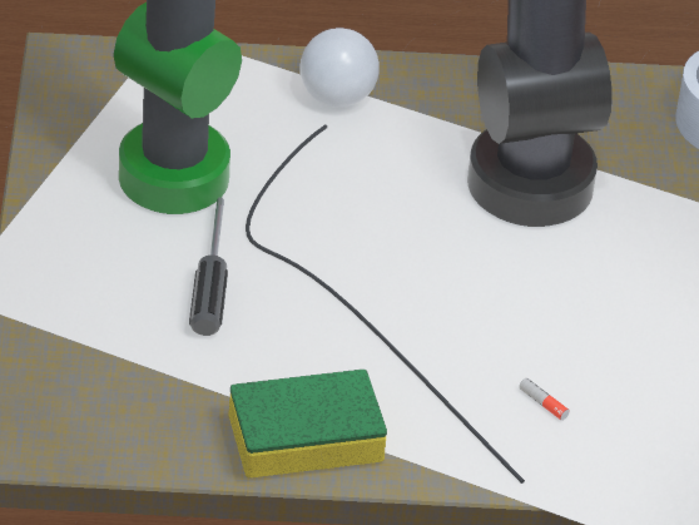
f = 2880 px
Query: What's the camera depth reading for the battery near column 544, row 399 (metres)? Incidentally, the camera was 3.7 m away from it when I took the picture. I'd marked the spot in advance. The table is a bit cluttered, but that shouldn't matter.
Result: 3.7 m
